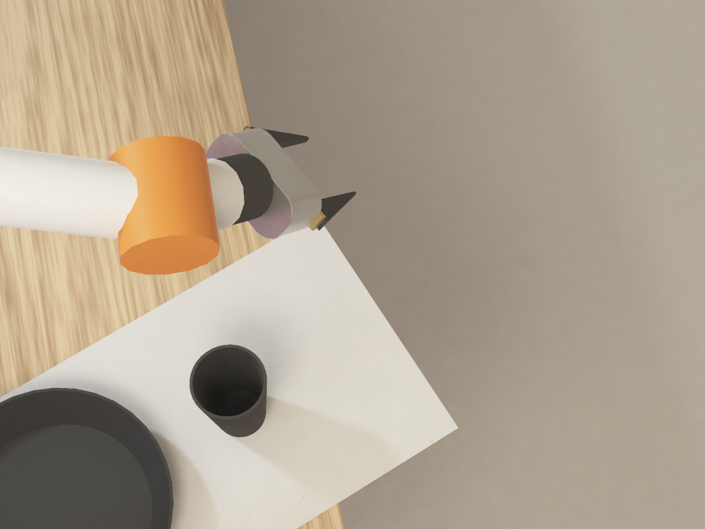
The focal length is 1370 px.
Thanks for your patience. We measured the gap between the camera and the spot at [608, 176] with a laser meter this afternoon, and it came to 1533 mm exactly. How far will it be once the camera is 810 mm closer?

723 mm

